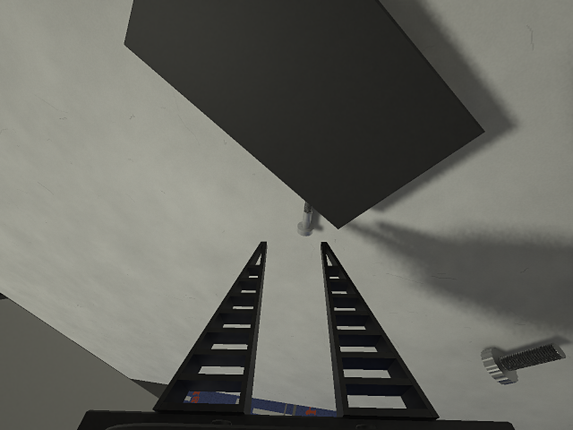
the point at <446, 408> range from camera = 28.2cm.
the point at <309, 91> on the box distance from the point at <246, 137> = 3.4cm.
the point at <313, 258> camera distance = 19cm.
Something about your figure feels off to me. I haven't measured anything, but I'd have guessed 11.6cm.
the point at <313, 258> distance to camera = 19cm.
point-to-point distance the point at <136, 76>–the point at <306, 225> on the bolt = 13.5cm.
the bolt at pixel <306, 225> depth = 16.1cm.
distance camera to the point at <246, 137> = 11cm.
